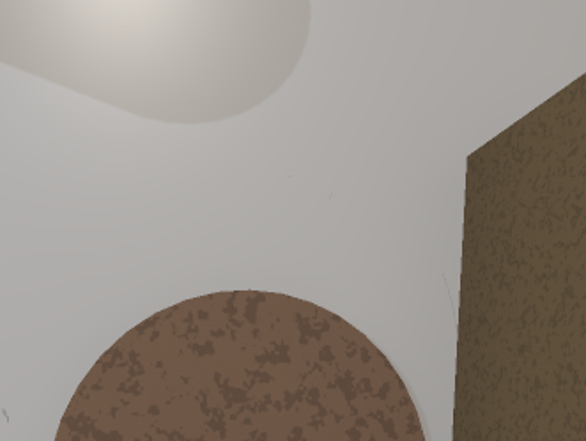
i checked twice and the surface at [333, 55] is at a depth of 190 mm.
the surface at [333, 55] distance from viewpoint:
190 mm.
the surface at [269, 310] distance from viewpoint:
163 mm.
